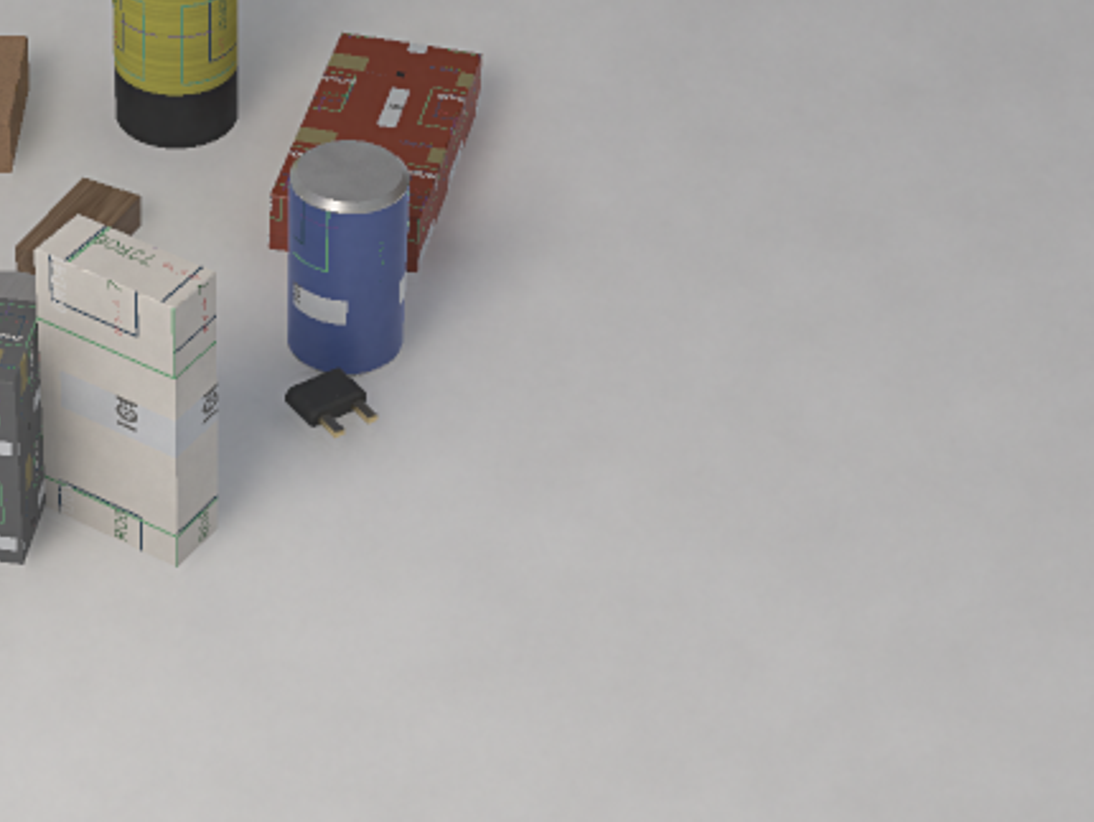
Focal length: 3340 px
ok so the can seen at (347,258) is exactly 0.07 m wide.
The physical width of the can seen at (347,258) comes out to 0.07 m.
